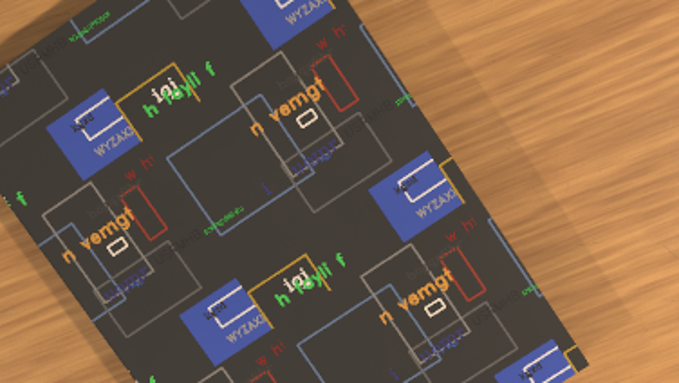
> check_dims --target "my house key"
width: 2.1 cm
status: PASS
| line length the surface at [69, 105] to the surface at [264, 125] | 7 cm. |
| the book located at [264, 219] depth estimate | 36 cm. |
